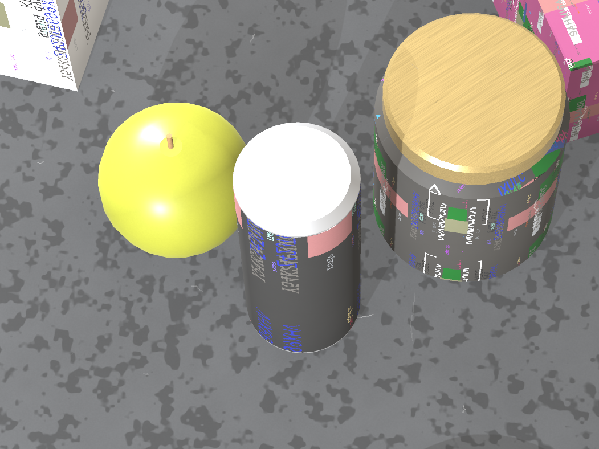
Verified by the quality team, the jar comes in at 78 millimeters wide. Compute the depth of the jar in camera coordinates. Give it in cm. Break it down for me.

Actual size = 7.8 cm, as given
Endpoints: (373, 145), (564, 148)
Apparent size = √((564 − 373)² + (148 − 145)²) = 191 px
Focal length ≈ 2160 px
Depth = focal length × actual size / apparent size = 2160 × 7.8 / 191 = 88.2 cm
